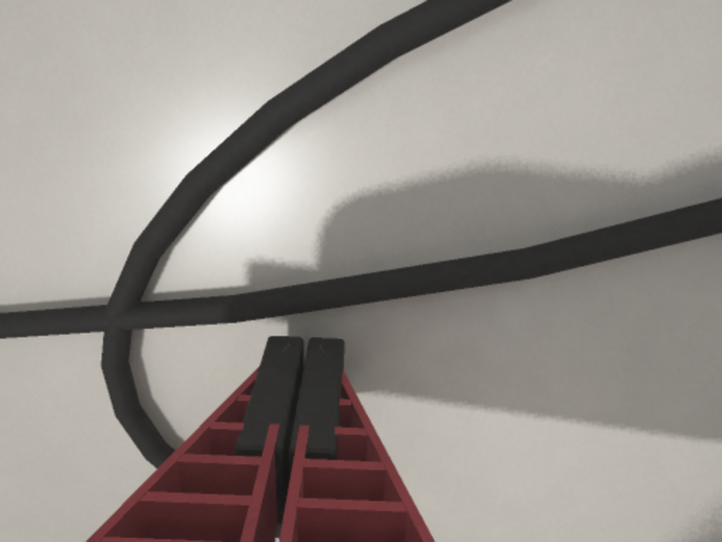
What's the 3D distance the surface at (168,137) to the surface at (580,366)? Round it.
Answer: 9 centimeters
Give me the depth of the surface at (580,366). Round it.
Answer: 11 centimeters
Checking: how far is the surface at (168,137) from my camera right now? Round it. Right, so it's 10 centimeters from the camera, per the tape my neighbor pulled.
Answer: 10 centimeters
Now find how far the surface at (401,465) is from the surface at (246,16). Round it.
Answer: 10 centimeters
